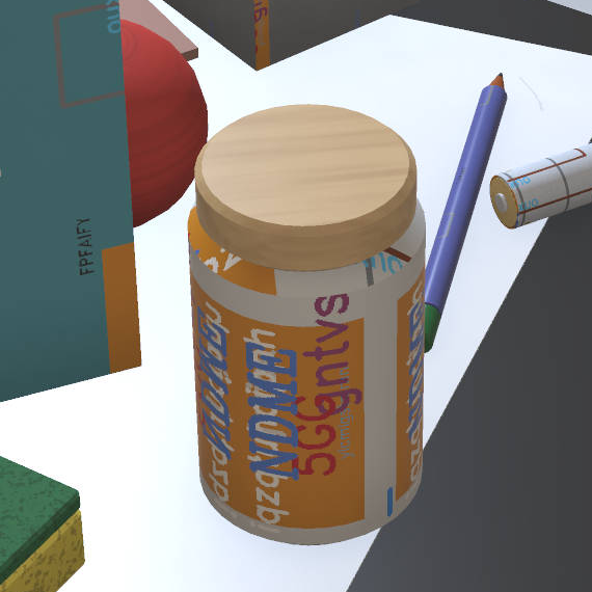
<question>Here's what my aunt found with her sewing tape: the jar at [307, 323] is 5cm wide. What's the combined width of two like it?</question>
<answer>10cm</answer>
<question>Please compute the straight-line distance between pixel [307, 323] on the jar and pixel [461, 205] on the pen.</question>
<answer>14cm</answer>
